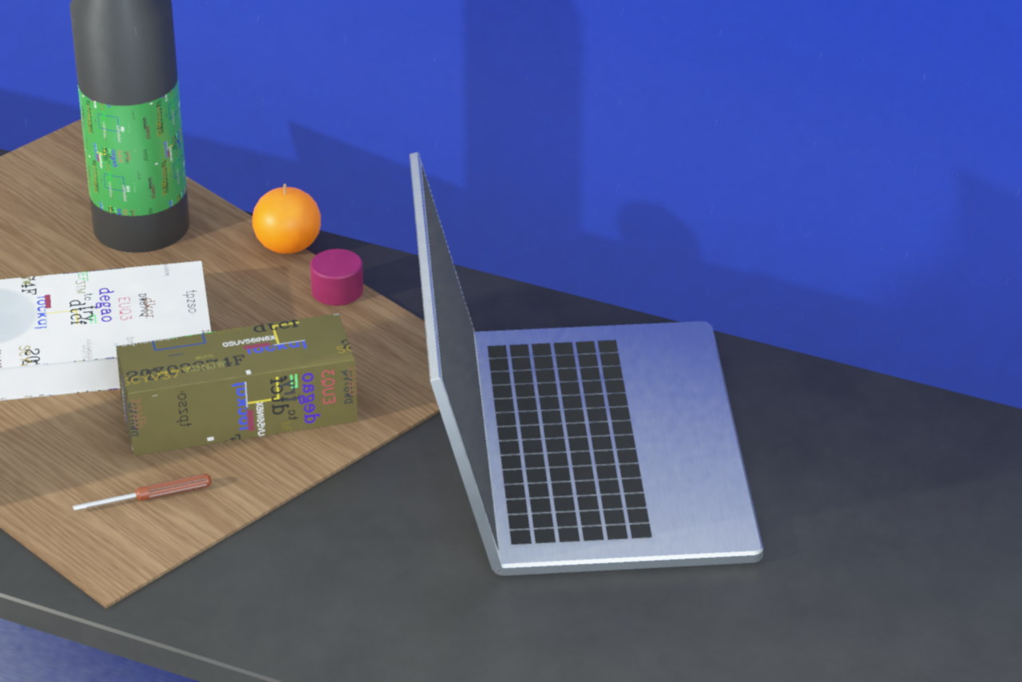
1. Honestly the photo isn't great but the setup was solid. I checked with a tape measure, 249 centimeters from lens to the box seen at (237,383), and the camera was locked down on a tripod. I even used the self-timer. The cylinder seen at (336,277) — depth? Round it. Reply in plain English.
The depth is 267 centimeters.
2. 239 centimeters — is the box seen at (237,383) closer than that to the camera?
no
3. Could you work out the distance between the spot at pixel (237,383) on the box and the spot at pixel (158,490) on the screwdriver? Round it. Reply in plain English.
12 centimeters
